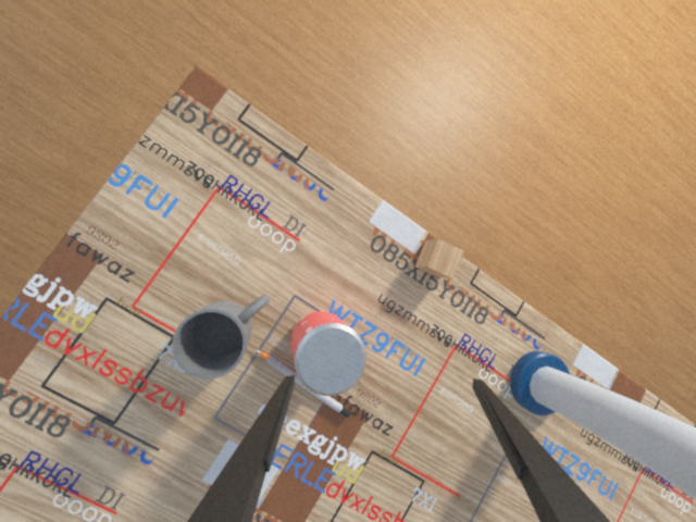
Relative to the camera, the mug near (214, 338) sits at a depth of 17 inches.
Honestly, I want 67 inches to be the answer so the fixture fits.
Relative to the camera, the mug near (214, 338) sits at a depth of 17 inches.
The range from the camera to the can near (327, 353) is 13.9 inches.
